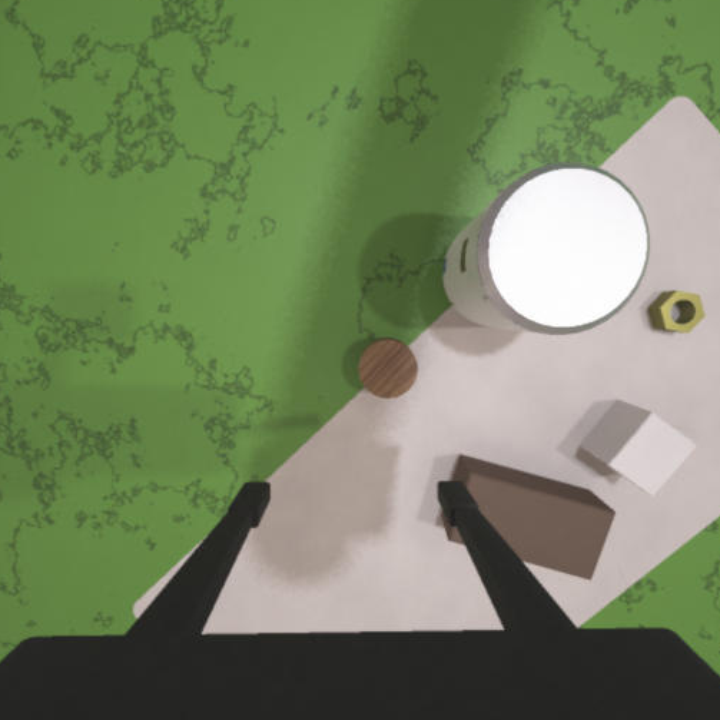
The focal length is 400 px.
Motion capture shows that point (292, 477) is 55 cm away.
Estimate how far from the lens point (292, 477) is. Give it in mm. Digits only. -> 550
